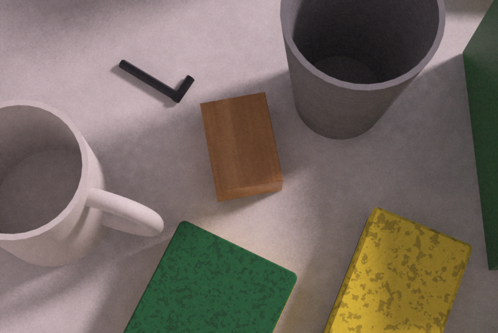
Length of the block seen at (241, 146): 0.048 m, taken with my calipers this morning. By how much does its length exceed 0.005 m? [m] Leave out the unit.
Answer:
0.043
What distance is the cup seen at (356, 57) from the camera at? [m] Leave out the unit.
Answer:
0.42
